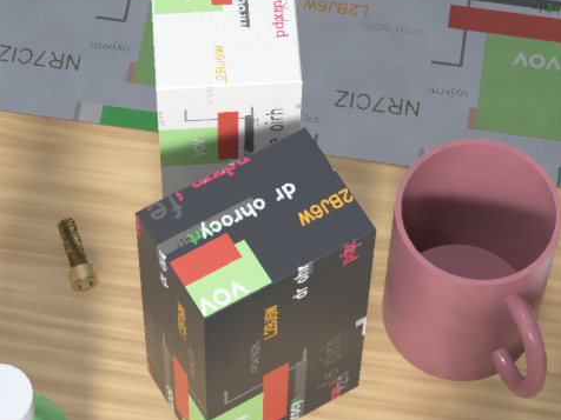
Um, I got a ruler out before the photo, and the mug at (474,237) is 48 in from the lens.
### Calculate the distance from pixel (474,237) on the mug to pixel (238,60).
8.8 in

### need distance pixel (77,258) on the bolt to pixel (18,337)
2.1 in

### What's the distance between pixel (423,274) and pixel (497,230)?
4.2 in

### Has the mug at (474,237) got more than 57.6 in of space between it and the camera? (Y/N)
N

